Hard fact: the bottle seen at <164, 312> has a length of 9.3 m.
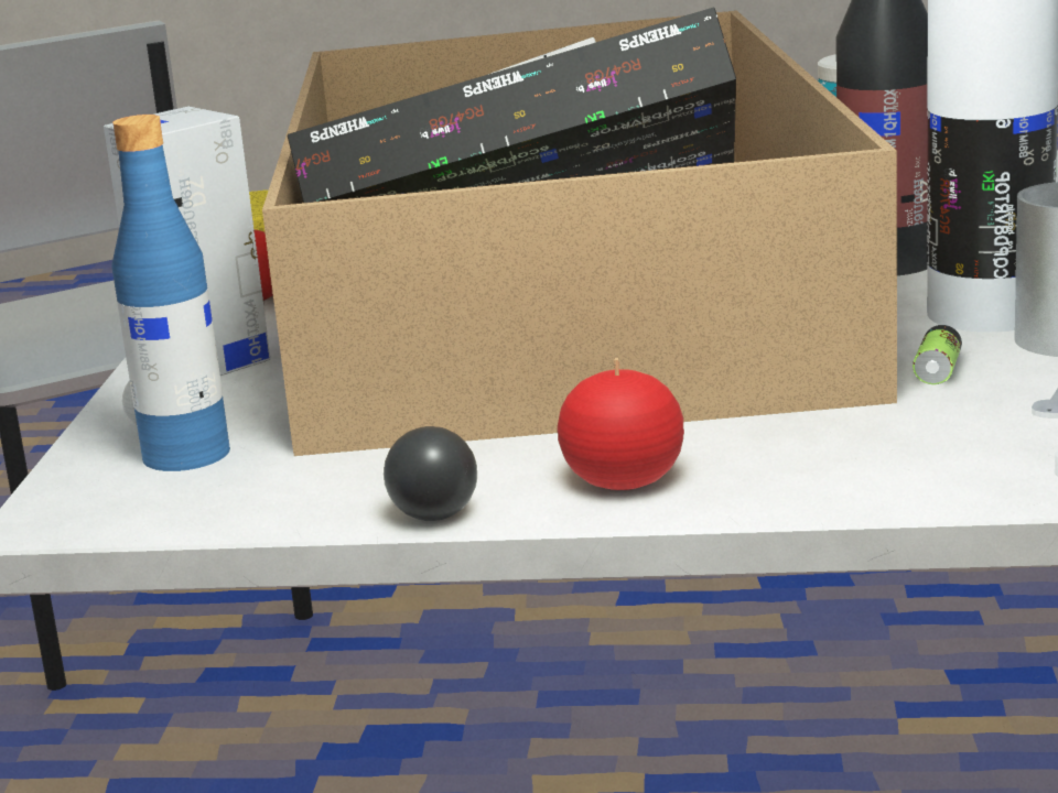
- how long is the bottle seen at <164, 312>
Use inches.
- Roughly 9.3in. The 9.3 m figure must have the wrong number or unit.
